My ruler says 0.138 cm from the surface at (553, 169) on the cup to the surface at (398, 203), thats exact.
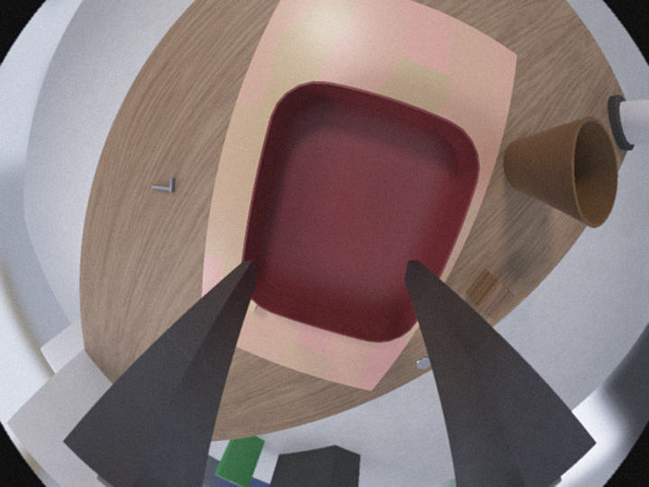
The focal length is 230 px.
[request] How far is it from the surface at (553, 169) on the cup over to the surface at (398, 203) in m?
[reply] 0.138 cm can't be right. It looks like about 0.138 metres.
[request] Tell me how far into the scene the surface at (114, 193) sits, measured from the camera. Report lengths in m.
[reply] 0.243 metres.
